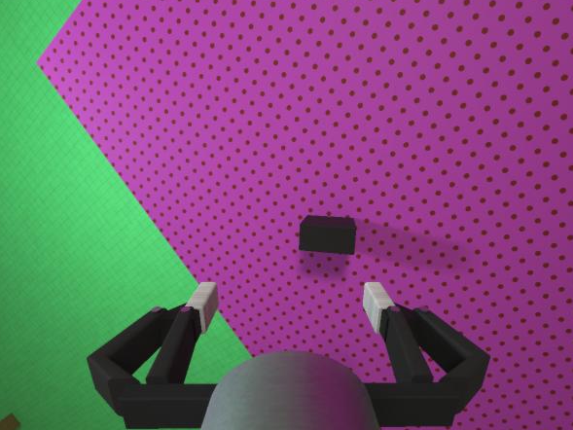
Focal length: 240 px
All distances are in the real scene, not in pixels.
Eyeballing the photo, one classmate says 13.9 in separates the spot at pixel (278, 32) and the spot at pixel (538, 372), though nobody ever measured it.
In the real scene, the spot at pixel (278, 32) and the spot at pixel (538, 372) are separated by 25.5 in, point to point.
